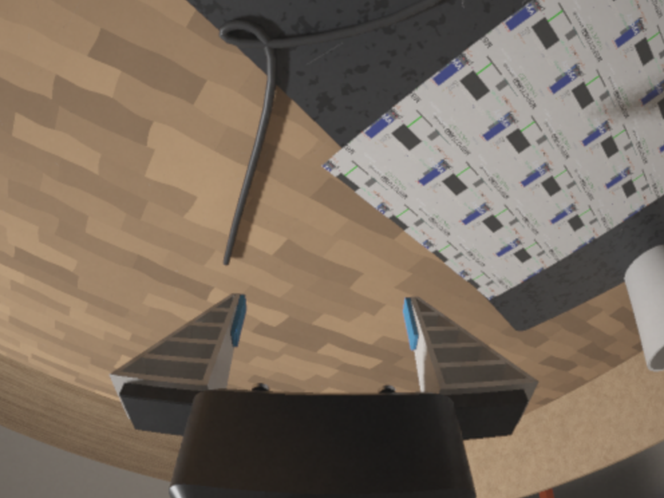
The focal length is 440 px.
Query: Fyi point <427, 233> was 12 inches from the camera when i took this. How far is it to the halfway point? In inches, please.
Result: 6 inches
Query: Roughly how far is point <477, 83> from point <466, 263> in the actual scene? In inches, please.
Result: 6 inches
